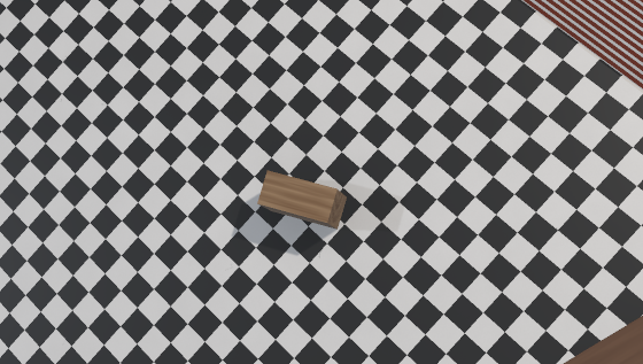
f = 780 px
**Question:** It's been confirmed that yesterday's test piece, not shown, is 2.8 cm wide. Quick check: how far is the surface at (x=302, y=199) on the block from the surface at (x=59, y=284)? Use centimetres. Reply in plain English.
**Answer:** A string stretched from the surface at (x=302, y=199) on the block to the surface at (x=59, y=284) would measure 16.5 cm.

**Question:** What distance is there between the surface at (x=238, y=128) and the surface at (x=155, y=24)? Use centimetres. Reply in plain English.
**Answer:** The segment joining the surface at (x=238, y=128) and the surface at (x=155, y=24) has a length of 8.8 cm.

